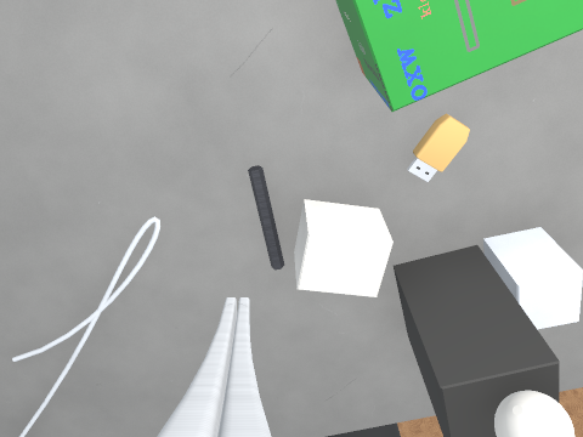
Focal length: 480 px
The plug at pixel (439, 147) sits 255 millimetres from the camera.
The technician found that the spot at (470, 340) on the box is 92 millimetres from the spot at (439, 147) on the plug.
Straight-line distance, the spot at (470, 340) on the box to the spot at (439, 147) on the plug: 92 millimetres.
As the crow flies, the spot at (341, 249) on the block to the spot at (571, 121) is 133 millimetres.
